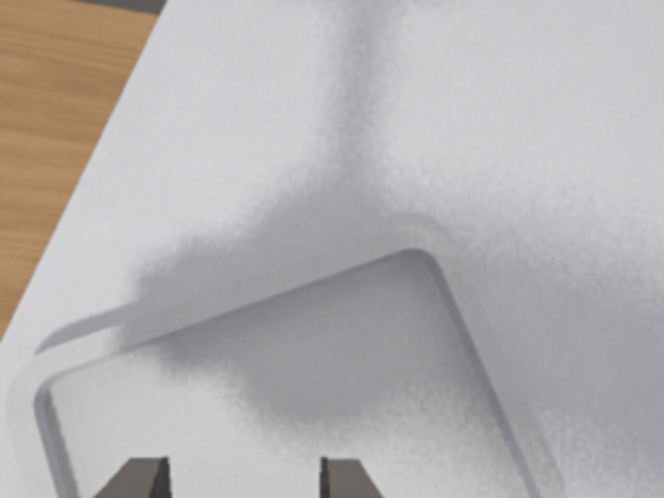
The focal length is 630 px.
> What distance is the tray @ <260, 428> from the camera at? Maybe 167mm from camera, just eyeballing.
approx. 206mm
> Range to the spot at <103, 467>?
approx. 197mm
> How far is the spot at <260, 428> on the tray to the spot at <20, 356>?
approx. 84mm
